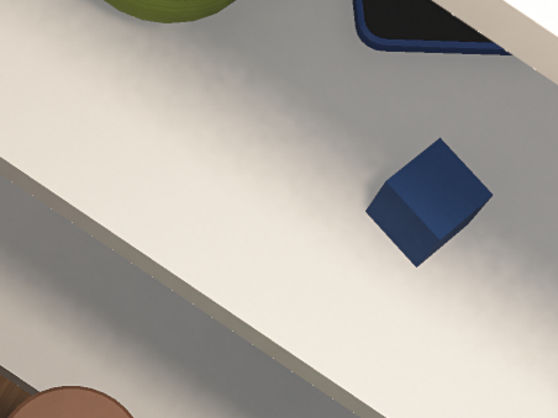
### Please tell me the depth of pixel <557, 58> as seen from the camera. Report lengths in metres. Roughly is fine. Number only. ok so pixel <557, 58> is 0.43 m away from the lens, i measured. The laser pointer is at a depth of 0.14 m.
0.43

